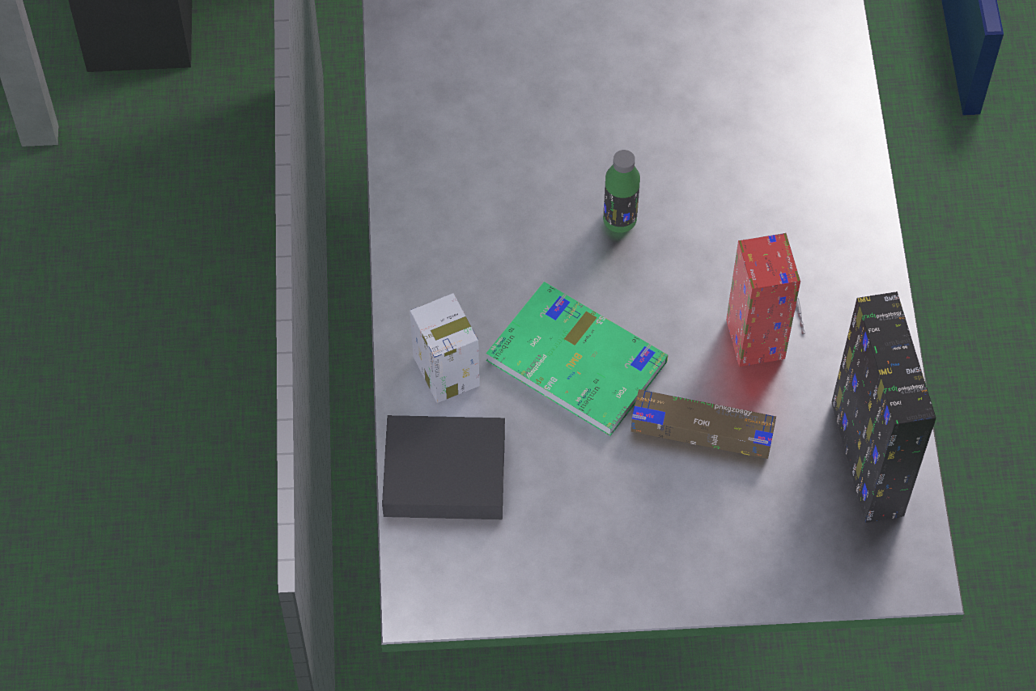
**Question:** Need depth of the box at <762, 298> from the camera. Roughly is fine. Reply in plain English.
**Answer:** Somewhere near 3.1 metres.

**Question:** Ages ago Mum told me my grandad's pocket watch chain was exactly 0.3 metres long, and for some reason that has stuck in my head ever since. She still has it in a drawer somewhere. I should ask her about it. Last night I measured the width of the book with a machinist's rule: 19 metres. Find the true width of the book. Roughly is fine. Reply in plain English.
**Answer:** About 0.2 metres, going by the photo. Is 19 metres a typo?

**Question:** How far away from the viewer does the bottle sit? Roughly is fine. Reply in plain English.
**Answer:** Approximately 3.3 metres.

